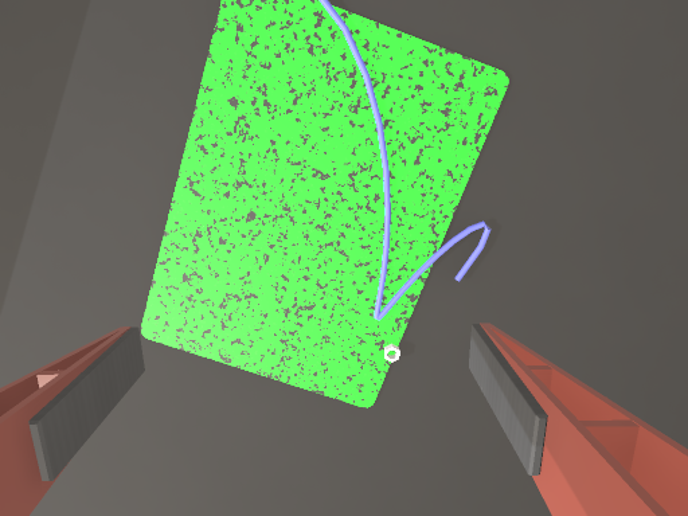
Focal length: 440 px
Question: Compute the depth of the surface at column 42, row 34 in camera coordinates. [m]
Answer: 0.328 meters

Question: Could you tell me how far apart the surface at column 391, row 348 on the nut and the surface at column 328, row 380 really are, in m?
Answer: 0.067 meters

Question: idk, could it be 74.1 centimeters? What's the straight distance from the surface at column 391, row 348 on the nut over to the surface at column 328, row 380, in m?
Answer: 0.067 meters

